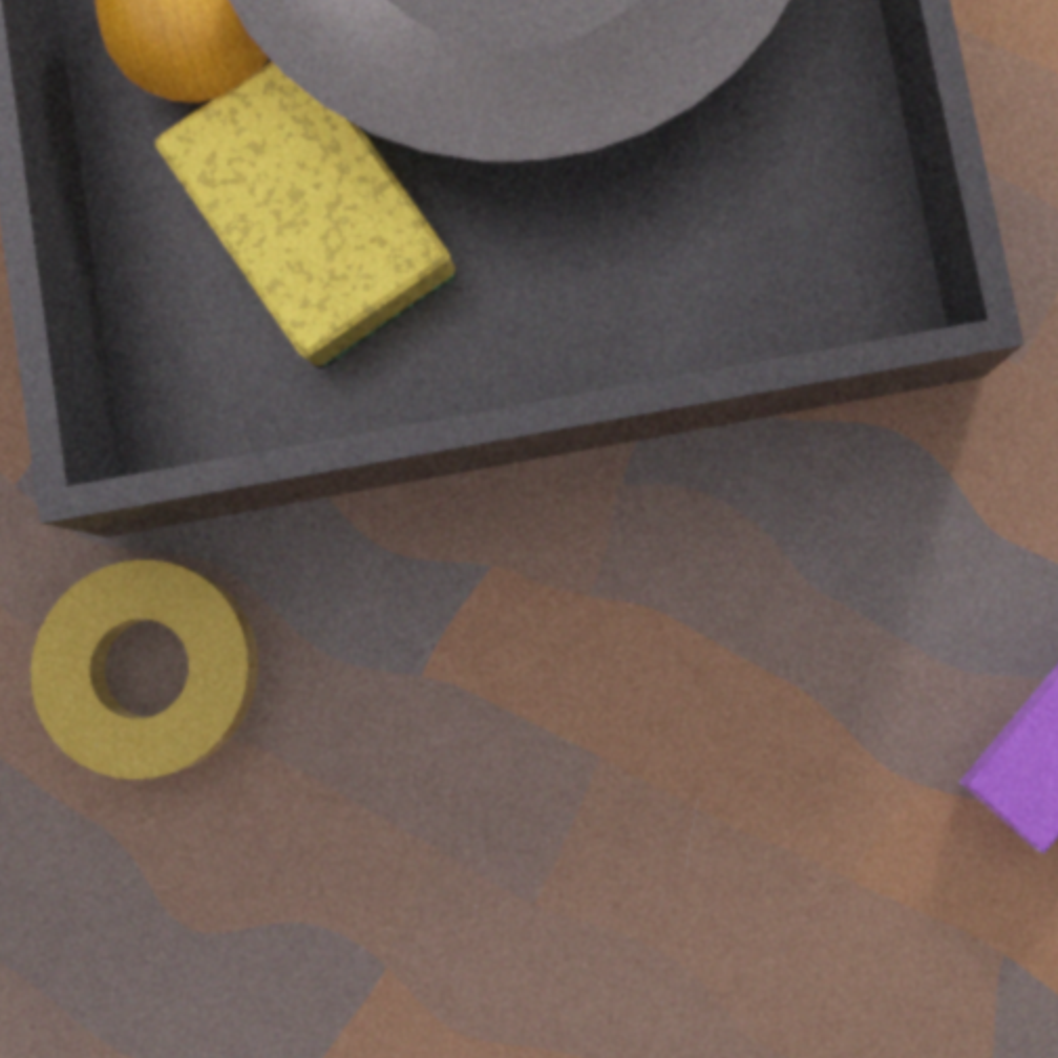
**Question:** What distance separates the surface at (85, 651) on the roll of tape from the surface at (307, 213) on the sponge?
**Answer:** 15.8 cm.

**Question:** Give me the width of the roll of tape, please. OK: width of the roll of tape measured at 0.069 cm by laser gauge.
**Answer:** About 7.2 cm, going by the photo. Is 0.069 cm a typo?

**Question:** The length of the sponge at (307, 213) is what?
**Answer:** 9.2 cm.

